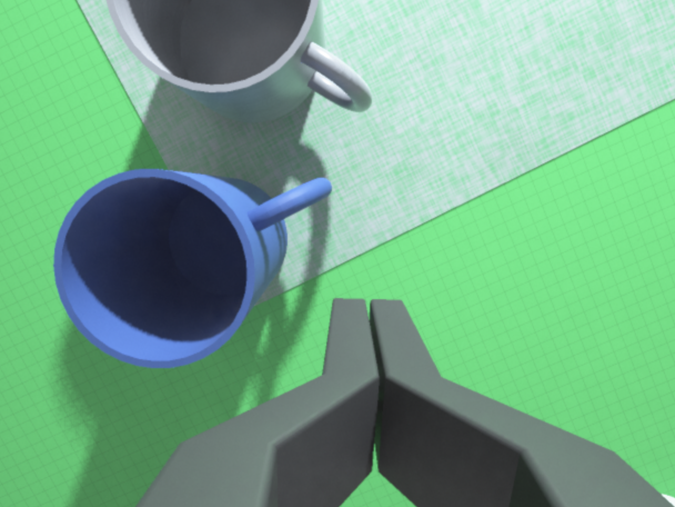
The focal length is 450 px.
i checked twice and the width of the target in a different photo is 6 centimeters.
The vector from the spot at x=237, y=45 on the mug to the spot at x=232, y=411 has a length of 23 centimeters.
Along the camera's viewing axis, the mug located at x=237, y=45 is 26 centimeters out.
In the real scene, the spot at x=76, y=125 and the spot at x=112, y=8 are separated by 12 centimeters, point to point.
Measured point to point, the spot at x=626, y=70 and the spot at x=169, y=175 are 27 centimeters apart.
